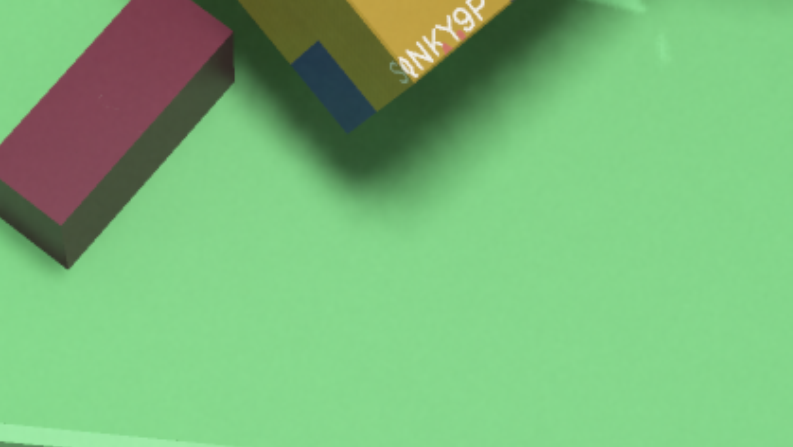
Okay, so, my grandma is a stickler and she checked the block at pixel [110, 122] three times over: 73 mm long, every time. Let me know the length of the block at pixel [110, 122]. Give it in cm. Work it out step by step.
Physical size ~ 7.3 cm (your figure)
No estimate is needed, so the answer is 7.3 cm.
